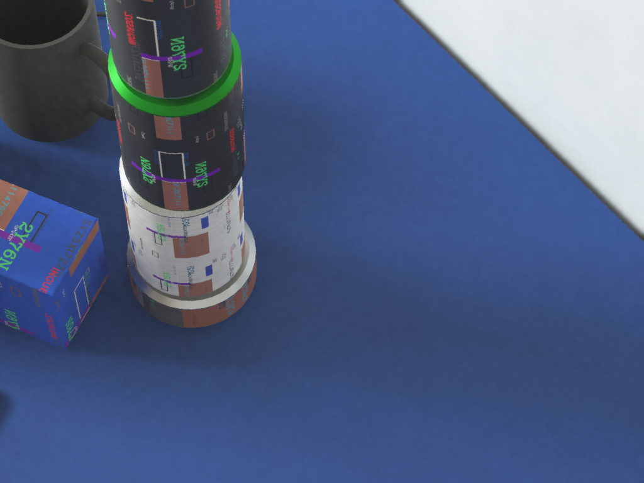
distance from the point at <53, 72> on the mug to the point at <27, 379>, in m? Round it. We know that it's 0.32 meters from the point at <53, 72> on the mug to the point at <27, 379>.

0.32 meters

